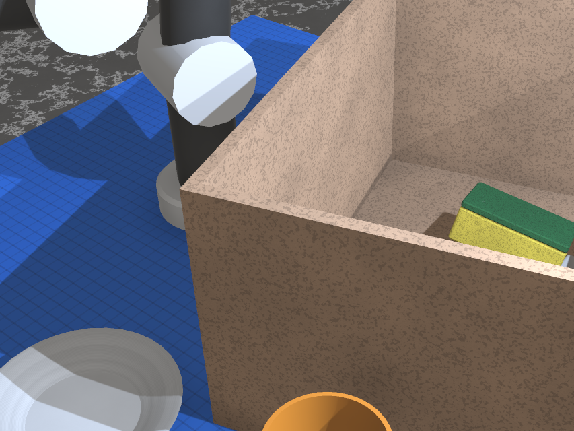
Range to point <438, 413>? It's about 0.567 meters away.
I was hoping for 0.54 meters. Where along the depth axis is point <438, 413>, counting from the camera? 0.567 meters or so.
